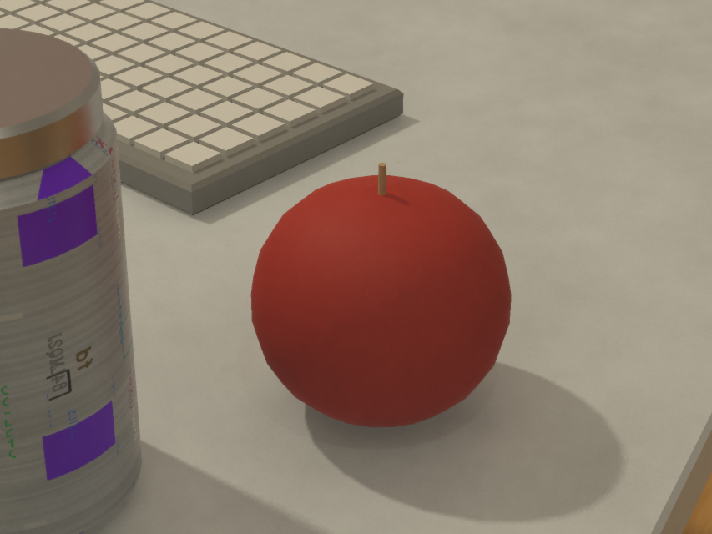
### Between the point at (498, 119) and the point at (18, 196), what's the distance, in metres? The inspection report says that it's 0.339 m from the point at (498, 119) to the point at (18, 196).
0.339

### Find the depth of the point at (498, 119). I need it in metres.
0.706

